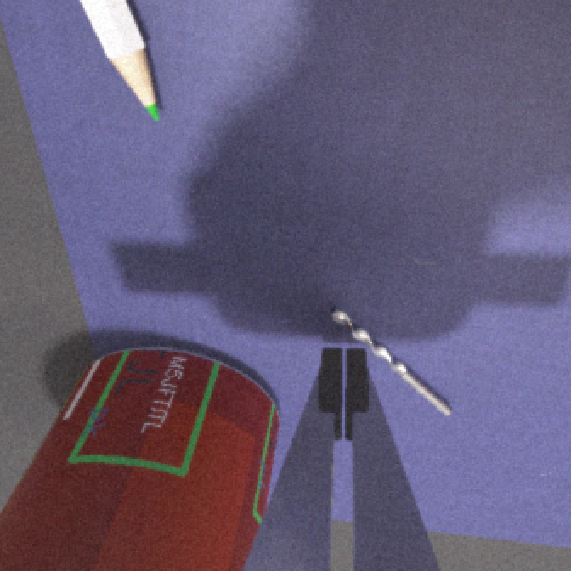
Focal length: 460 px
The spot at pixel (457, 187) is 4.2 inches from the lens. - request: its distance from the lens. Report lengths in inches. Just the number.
4.2
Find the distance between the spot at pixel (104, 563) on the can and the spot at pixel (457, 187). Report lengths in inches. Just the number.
4.7
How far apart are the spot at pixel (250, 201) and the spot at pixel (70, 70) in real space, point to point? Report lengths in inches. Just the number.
1.9
